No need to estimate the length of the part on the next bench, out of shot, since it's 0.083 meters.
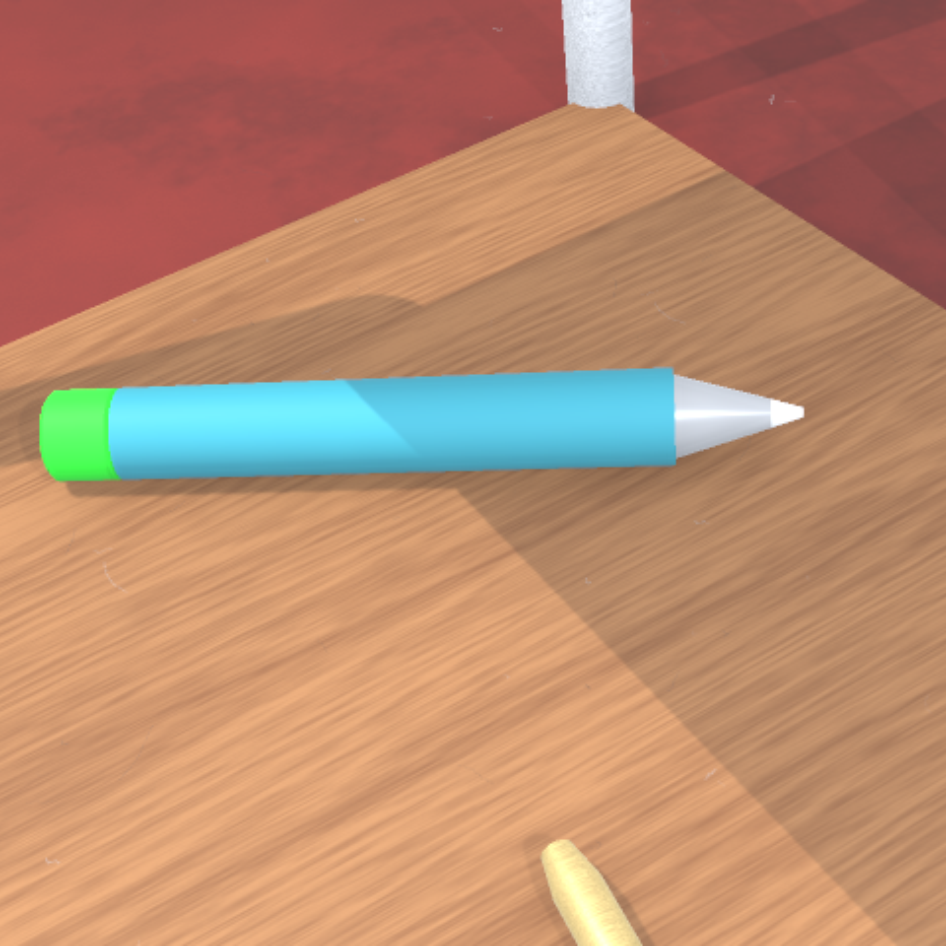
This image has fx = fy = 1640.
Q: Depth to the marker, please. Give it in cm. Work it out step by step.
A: Actual span ≈ 14.1 cm
Edges: (40, 439), (802, 411)
Apparent span = √((802 - 40)² + (439 - 411)²) = 763 px
Distance from the camera = focal length · actual span / apparent span = 1640 · 14.1 / 763 = 30.3 cm
